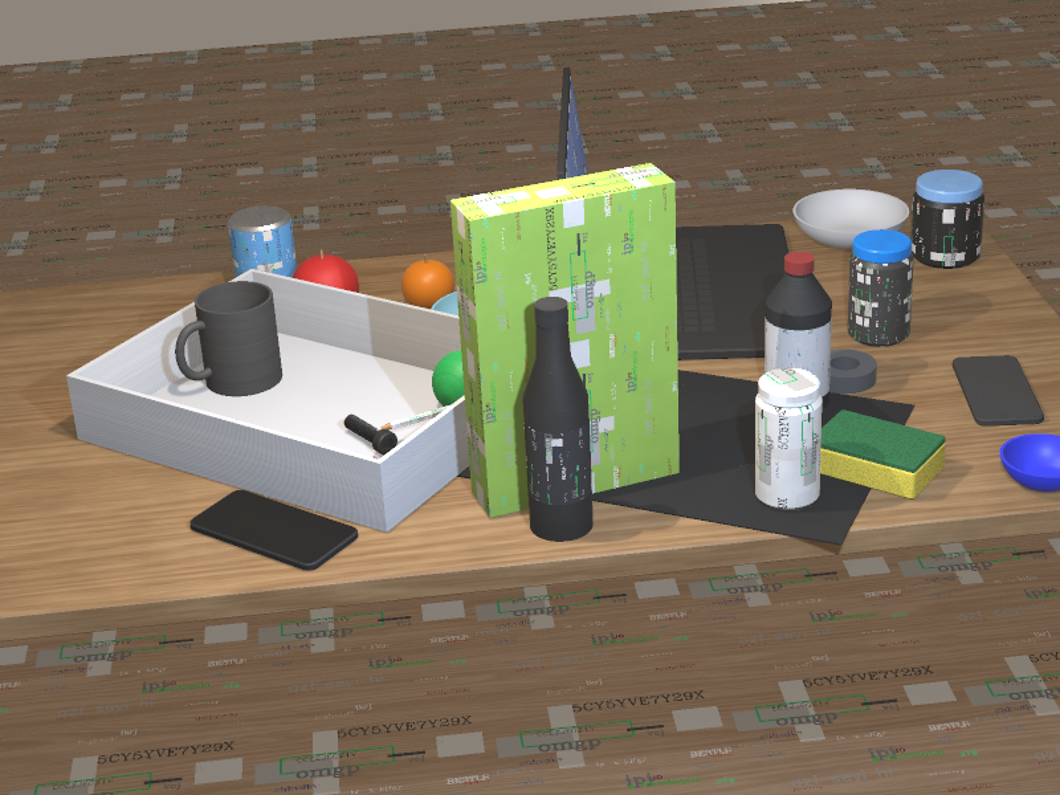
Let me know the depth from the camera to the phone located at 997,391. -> ~6.5 ft.
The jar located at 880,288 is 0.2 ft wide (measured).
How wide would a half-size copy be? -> 0.1 ft.
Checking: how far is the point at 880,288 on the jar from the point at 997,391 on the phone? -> ~0.5 ft.
